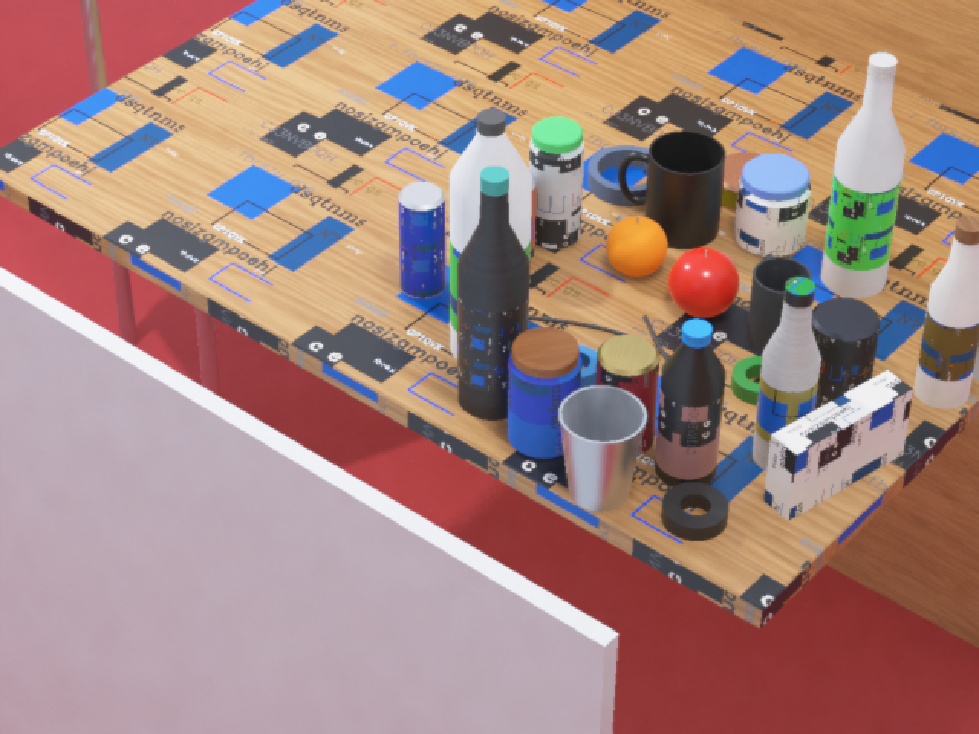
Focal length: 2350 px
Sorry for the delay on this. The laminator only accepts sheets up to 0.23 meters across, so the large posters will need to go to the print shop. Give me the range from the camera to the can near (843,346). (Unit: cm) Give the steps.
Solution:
Physical size ≈ 5.9 cm
Opposite edges: (820, 352), (875, 349)
Size in pixels = √((875 - 820)² + (352 - 349)²) = 55 px
Depth = focal length × physical size / size in pixels = 2350 × 5.9 / 55 = 252.1 cm
